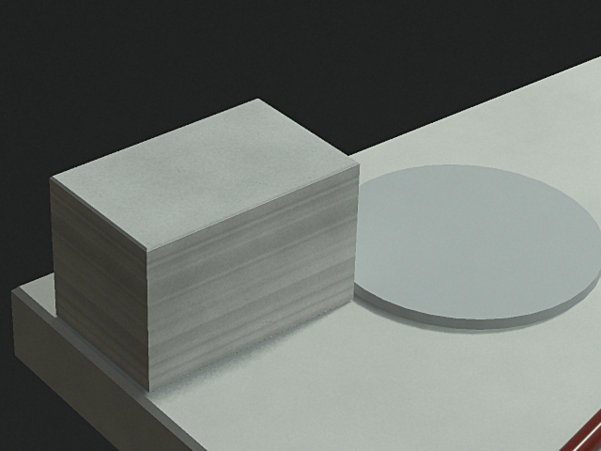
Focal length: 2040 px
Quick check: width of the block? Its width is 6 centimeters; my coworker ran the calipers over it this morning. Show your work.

True size = 6.0 cm (as stated)
No estimate is needed, so the answer is 6.0 cm.
